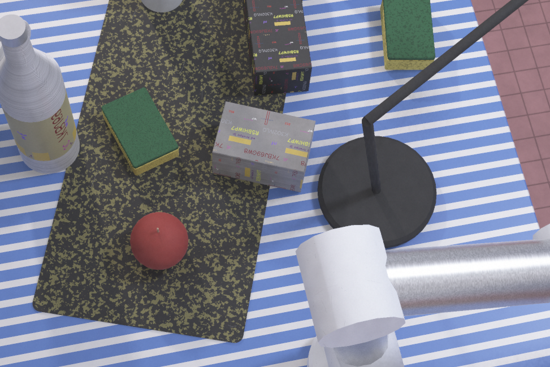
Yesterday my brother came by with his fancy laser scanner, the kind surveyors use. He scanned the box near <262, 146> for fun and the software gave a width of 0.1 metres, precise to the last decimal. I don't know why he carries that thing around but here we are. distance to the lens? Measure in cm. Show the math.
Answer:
Real span = 10.0 cm, as given
Endpoints: (216, 136), (308, 156)
Span in the image = √((308 - 216)² + (156 - 136)²) = 94 px
Focal length ≈ 1160 px
Distance from the camera = focal length × real span / span in the image = 1160 × 10.0 / 94 = 123.4 cm
